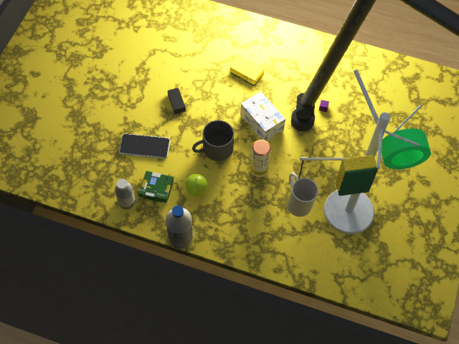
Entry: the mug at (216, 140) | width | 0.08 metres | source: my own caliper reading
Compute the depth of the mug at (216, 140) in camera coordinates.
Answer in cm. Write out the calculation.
Actual size = 8.0 cm (your figure)
Endpoints: (202, 133), (233, 147)
Size in the image = sqrt((233 - 202)^2 + (147 - 133)^2) = 34 px
Focal length ≈ 710 px
Distance = focal length * actual size / size in the image = 710 * 8.0 / 34 = 167.1 cm
